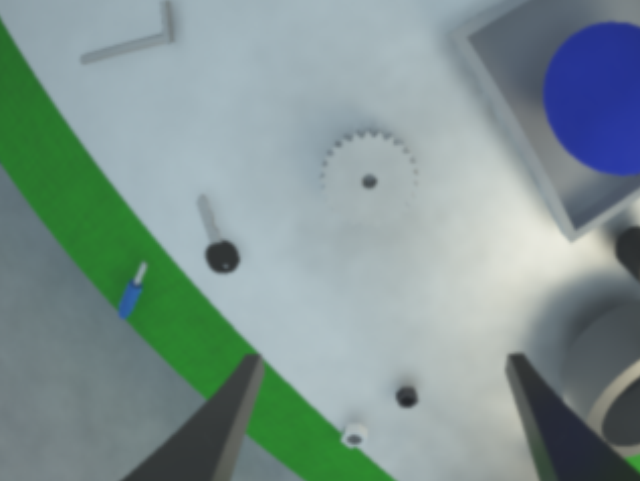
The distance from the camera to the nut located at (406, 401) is 27.3 cm.
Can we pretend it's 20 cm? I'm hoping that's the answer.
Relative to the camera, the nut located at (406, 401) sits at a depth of 27.3 cm.
